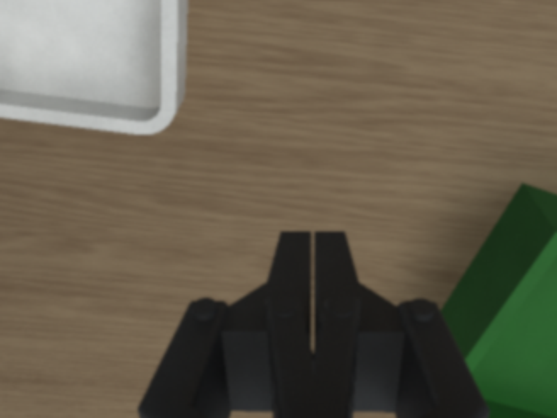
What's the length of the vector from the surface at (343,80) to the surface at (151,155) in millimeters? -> Around 93 mm.
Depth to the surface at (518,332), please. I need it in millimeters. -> Around 286 mm.
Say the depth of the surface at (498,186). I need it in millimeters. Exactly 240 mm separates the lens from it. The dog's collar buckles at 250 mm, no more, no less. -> 240 mm.
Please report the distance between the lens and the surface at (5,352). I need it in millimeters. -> Around 315 mm.
